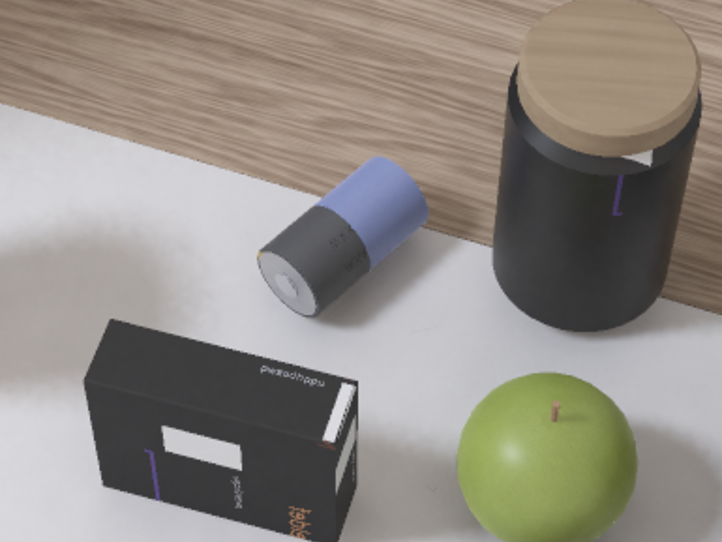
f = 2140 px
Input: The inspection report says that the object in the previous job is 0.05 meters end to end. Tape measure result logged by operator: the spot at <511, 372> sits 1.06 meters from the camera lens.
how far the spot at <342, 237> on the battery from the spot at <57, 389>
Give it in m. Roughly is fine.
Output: 0.16
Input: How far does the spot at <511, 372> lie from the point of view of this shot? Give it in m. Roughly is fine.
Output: 1.06
